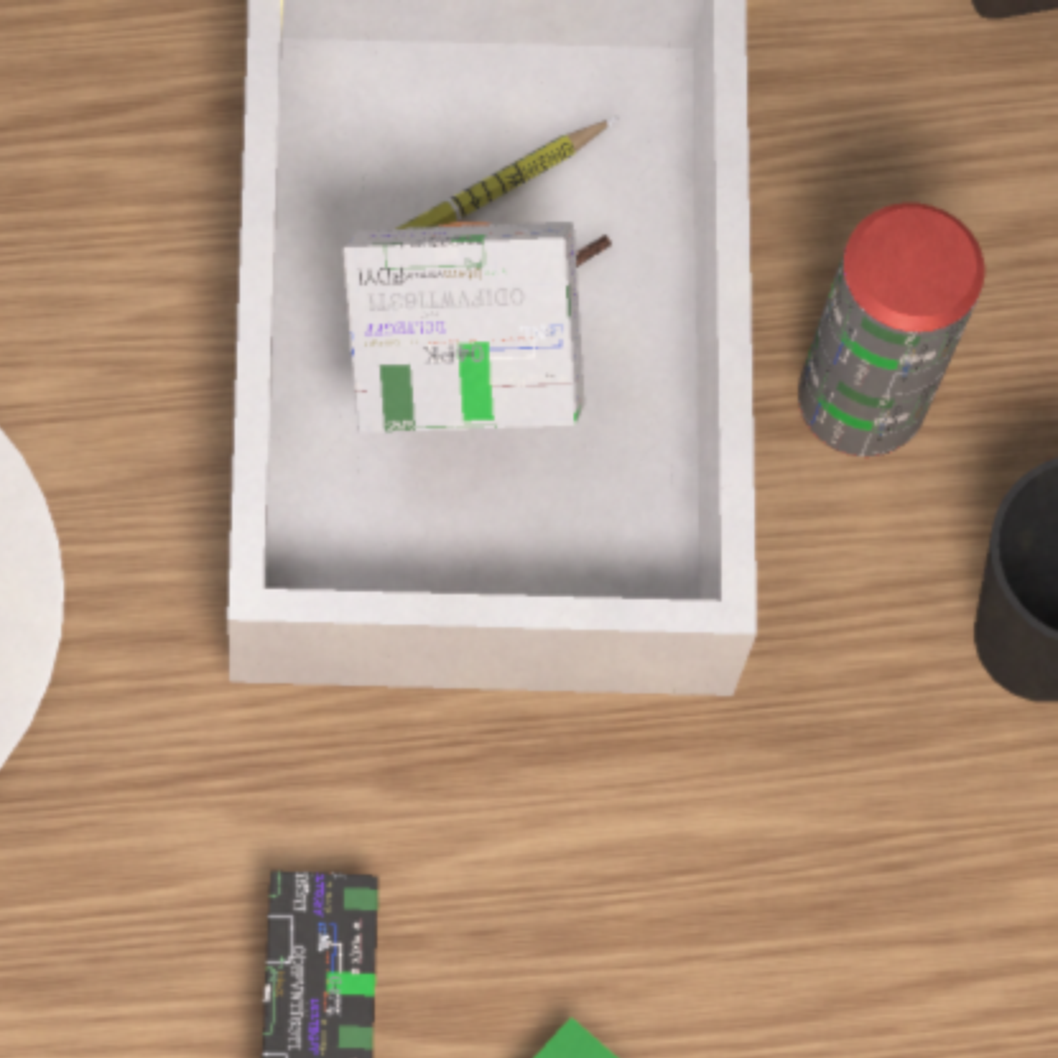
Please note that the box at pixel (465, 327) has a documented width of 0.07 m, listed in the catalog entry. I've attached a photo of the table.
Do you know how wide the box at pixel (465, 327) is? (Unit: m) 0.07 m
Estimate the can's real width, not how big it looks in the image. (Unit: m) approximately 0.04 m
